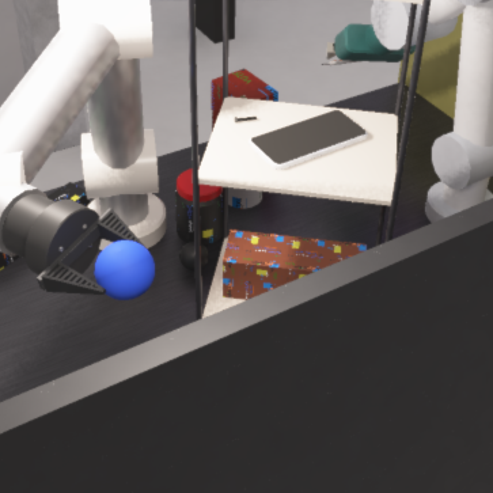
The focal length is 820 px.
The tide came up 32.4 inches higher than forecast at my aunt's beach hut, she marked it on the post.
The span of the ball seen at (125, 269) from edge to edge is 2.1 inches.
